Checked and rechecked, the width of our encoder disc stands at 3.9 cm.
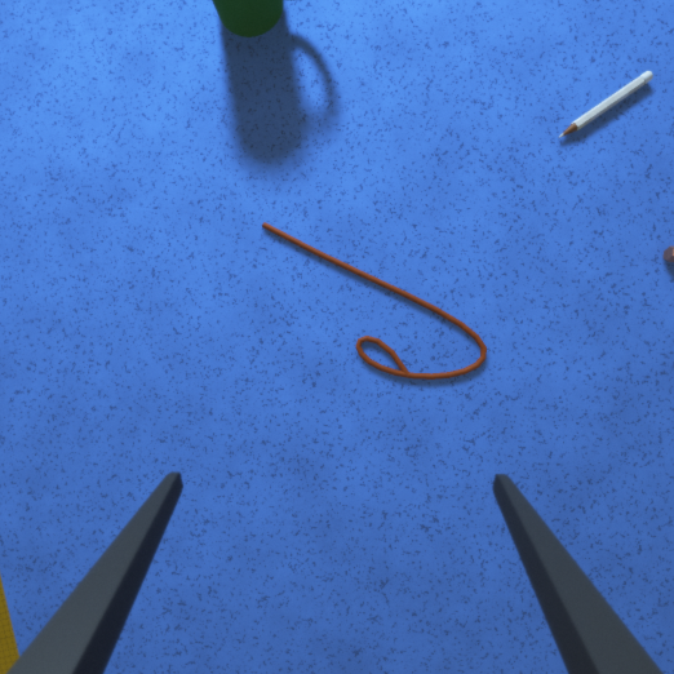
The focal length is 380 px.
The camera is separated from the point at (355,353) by 35.3 cm.
